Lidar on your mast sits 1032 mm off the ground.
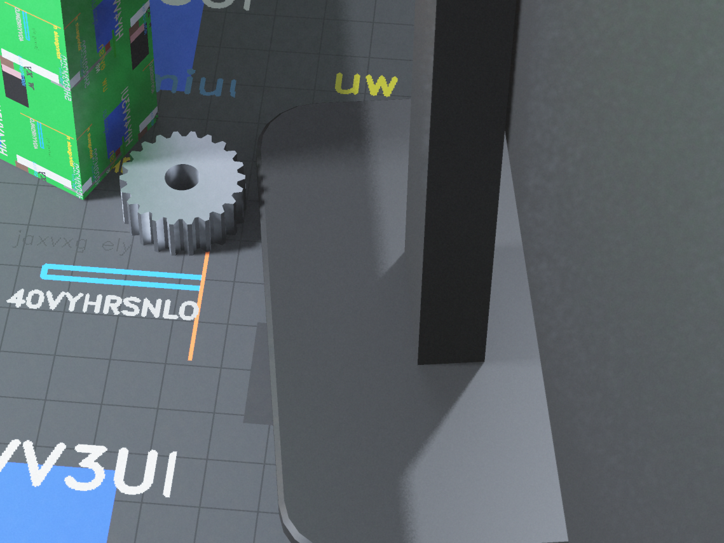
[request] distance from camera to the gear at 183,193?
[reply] It's roughly 925 mm from the lens.
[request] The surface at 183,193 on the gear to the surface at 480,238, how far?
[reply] I get 146 mm.
